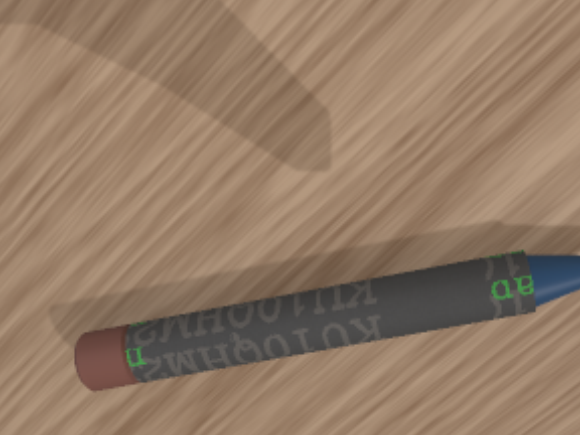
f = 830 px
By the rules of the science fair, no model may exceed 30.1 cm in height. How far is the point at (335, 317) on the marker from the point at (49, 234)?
5.9 cm
